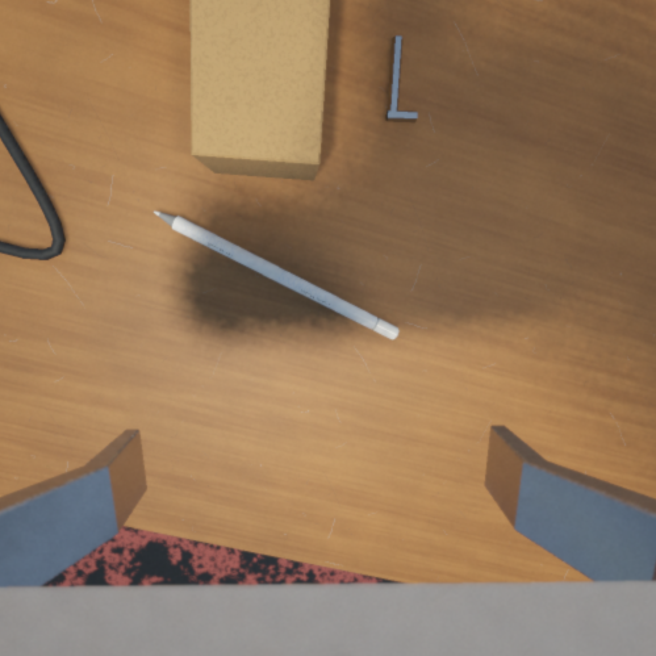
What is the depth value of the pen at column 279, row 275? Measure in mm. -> 204 millimetres.
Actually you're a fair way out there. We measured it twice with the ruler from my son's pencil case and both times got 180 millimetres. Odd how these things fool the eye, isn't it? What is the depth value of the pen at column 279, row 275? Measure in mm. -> 180 millimetres.
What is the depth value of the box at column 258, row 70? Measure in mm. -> 130 millimetres.
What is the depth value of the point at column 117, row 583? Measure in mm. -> 830 millimetres.
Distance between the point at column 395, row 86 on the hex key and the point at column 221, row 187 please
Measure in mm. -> 83 millimetres.
